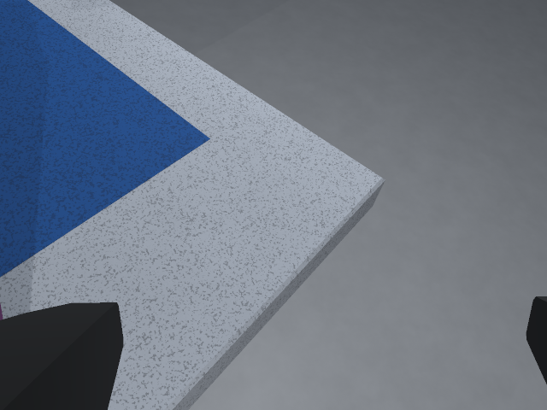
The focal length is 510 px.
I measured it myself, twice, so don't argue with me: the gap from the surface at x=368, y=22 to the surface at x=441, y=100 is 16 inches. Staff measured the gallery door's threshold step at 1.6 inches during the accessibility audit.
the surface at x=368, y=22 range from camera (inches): 68.2
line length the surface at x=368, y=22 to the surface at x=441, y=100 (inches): 16
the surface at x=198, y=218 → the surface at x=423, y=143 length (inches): 48.3
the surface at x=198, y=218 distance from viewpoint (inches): 10.6
